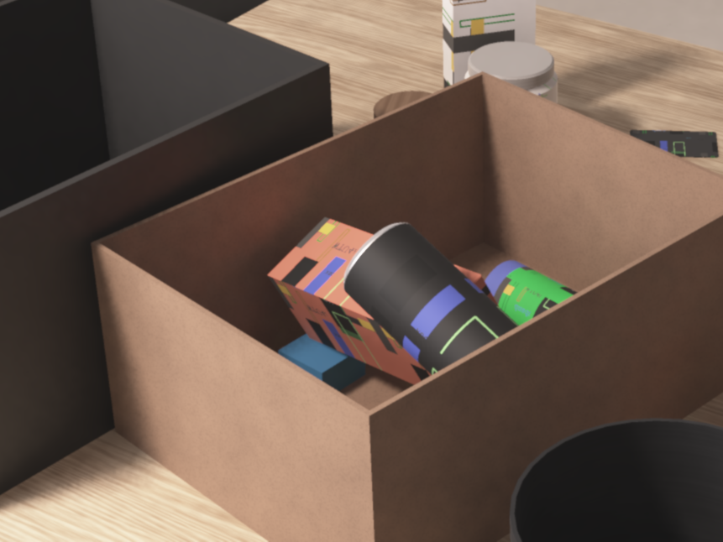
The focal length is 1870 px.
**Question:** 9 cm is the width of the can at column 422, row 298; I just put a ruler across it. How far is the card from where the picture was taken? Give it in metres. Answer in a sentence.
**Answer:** Along the camera's viewing axis, the card is 2.56 metres out.

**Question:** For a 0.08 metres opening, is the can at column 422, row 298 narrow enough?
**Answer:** no

